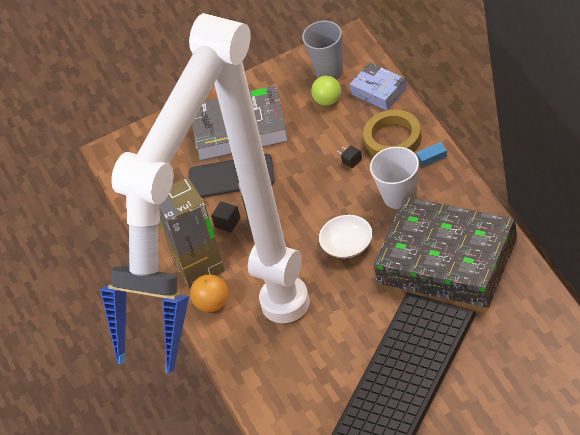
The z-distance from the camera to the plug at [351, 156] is 3.86 m.
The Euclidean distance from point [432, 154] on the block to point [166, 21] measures 1.62 m.
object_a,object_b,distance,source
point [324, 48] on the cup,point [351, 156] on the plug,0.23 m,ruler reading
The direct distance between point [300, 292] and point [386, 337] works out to 0.18 m.
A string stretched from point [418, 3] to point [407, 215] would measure 1.6 m.
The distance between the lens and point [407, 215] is 3.73 m.
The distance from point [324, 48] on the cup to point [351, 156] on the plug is 0.23 m.
